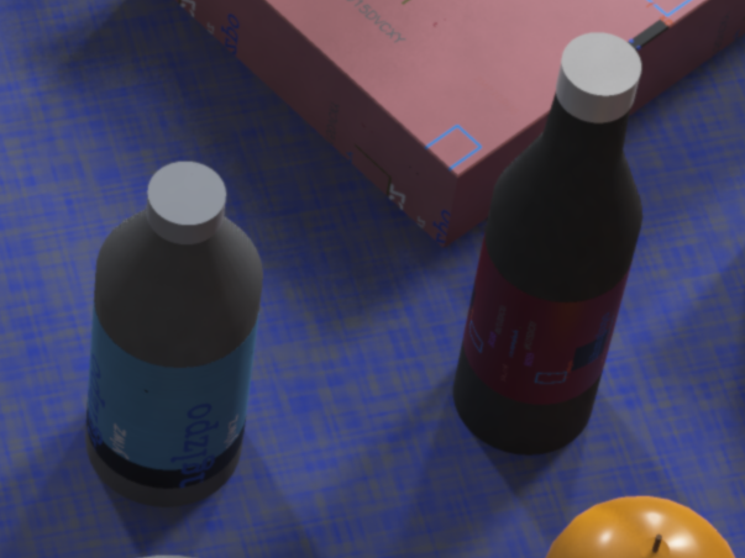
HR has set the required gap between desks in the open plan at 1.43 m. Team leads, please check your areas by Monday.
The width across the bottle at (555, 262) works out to 0.06 m.
